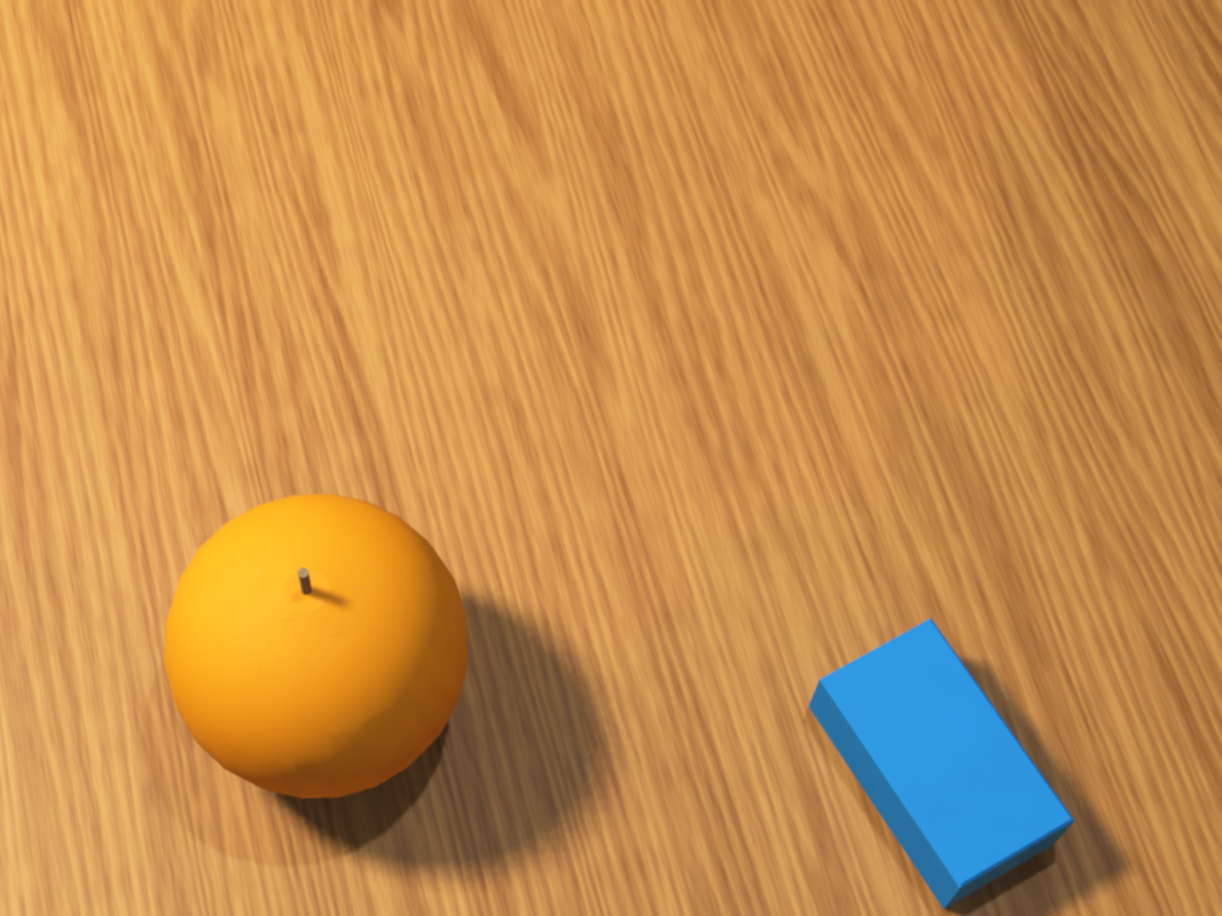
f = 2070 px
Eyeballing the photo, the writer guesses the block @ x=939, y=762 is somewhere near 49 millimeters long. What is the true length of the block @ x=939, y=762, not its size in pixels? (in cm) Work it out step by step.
Distance from the camera: about 51.4 cm
Edges: (868, 654), (1011, 868)
Apparent size = sqrt((1011 - 868)^2 + (868 - 654)^2) = 257 px
True size = distance from the camera * apparent size / focal length = 51.4 * 257 / 2070 = 6.4 cm
